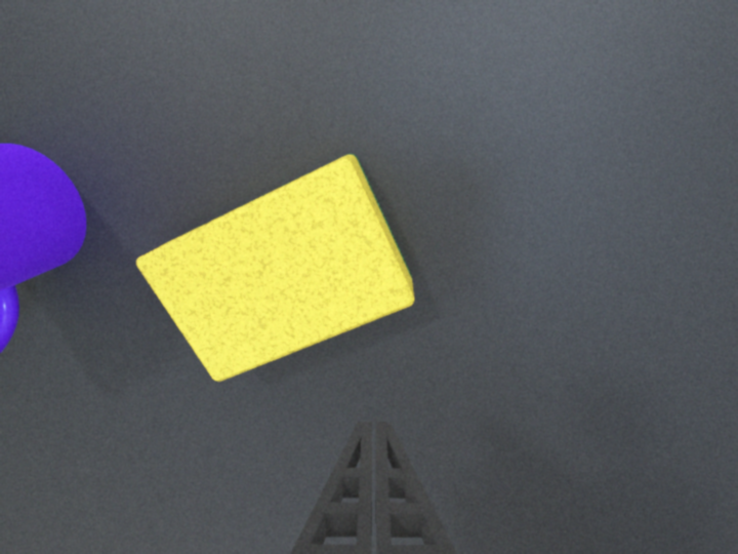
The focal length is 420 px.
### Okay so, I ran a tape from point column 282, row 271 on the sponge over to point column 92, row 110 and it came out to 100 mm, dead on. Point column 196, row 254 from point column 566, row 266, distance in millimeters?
~148 mm

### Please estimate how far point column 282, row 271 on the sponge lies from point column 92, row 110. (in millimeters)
100 mm

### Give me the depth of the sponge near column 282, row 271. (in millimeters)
~156 mm

